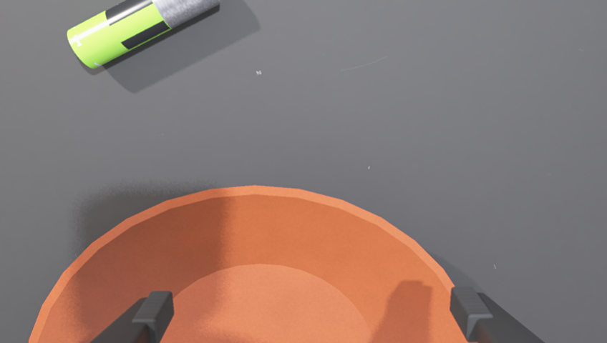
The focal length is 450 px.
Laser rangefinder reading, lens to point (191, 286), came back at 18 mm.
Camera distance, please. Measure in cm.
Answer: Roughly 17.9 centimeters. The 18 mm figure must have the wrong number or unit.
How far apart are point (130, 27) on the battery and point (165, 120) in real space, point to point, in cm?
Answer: 3.5 centimeters
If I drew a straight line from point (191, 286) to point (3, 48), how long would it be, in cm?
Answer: 11 centimeters
